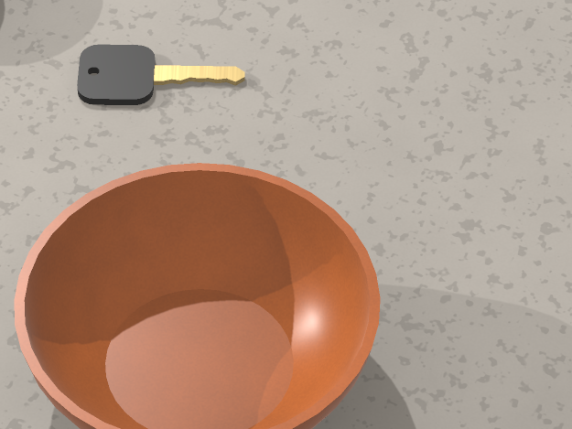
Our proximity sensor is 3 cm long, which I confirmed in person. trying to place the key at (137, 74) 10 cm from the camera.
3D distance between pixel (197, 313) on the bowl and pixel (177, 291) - 1 cm
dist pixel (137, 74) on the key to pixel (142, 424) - 15 cm
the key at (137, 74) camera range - 75 cm
